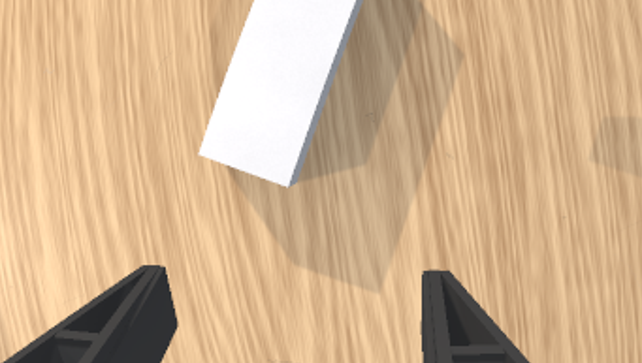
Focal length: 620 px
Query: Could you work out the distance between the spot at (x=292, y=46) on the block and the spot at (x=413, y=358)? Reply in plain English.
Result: The segment joining the spot at (x=292, y=46) on the block and the spot at (x=413, y=358) has a length of 11.4 cm.
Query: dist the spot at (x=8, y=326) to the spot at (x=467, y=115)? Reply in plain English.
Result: As the crow flies, the spot at (x=8, y=326) to the spot at (x=467, y=115) is 19.3 cm.
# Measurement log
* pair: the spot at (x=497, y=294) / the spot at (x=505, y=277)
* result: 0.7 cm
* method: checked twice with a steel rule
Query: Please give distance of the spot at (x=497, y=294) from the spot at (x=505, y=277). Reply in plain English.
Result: The Euclidean distance from the spot at (x=497, y=294) to the spot at (x=505, y=277) measures 0.7 cm.
